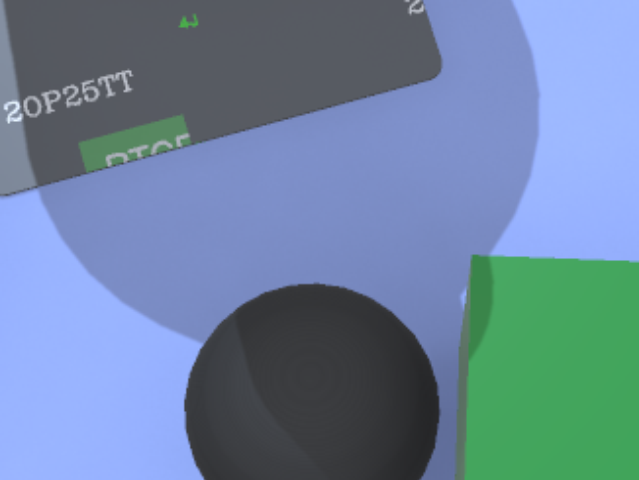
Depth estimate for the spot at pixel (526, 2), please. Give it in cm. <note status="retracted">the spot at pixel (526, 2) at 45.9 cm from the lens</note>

Depth: 50.4 cm.

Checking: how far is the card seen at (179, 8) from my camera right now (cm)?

The camera is 50.4 cm from the card seen at (179, 8).

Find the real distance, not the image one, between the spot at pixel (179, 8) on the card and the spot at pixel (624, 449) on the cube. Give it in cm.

Roughly 13.2 cm in a straight line.

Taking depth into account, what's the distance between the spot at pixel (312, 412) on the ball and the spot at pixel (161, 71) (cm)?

About 9.1 cm apart.

